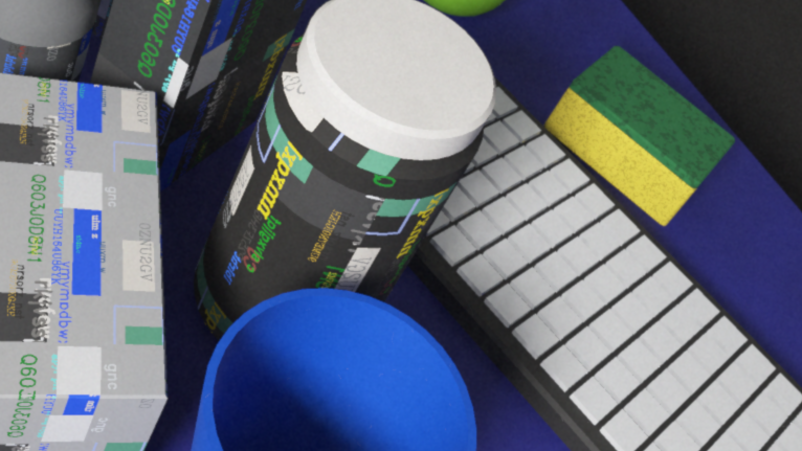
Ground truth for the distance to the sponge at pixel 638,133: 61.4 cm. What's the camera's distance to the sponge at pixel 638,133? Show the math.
Depth = 61.4 cm (as stated)
Answer: 61.4 cm
